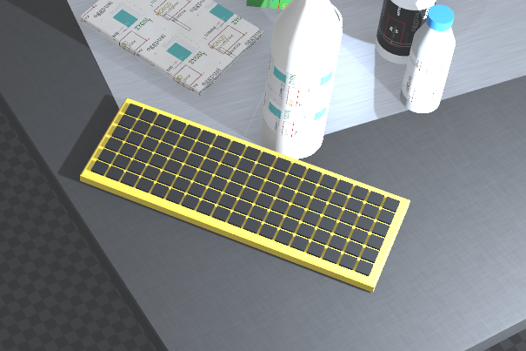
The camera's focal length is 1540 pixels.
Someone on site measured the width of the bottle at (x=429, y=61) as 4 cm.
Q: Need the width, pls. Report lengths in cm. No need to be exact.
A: 4 cm
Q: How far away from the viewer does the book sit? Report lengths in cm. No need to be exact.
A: 165 cm
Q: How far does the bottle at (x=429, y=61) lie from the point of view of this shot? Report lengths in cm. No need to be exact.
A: 152 cm
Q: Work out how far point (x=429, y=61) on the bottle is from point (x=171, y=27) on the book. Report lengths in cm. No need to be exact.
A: 28 cm
